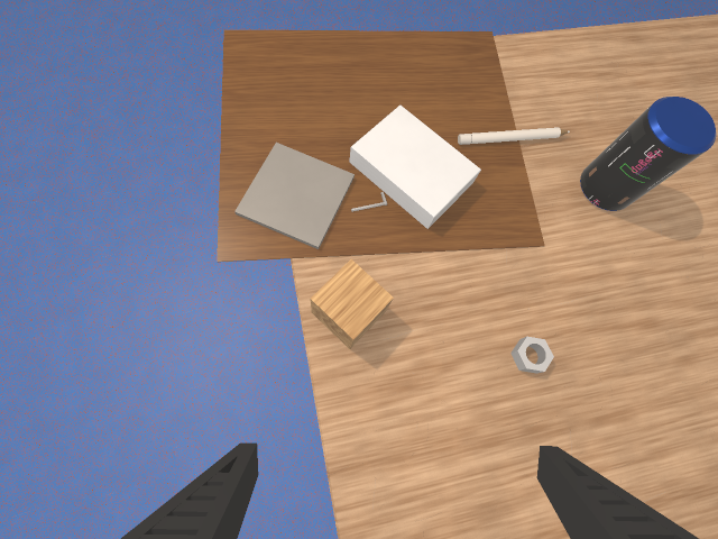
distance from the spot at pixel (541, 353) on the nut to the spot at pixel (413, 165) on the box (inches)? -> 9.3
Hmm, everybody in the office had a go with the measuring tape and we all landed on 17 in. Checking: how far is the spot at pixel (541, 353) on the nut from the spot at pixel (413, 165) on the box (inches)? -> 17
